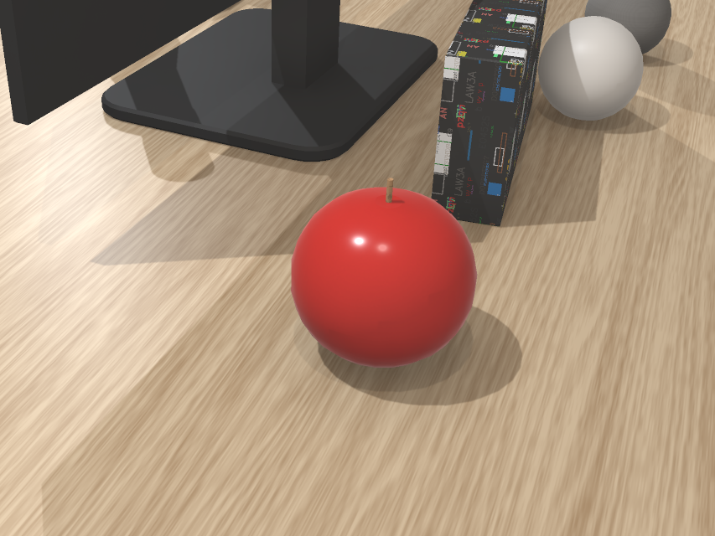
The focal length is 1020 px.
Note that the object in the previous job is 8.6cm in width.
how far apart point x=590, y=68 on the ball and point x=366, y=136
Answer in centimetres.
14.5cm
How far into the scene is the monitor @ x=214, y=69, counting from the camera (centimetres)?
69.7cm
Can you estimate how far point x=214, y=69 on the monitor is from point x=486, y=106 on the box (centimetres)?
24.9cm
